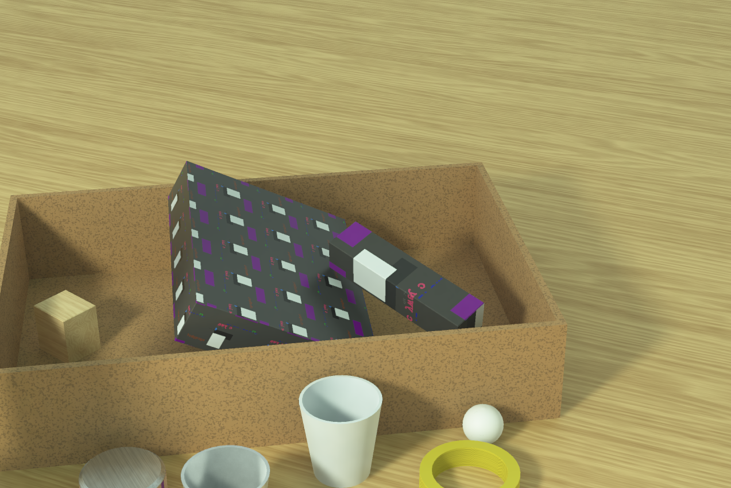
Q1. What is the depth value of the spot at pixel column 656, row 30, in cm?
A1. The camera is 251 cm from the spot at pixel column 656, row 30.

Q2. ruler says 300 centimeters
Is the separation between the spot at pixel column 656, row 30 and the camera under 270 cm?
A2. no

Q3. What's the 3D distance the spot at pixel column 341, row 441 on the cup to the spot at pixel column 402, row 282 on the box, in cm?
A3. Straight line: 27 cm.

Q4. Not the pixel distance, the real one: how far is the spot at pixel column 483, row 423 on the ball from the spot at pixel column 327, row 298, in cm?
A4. 27 cm

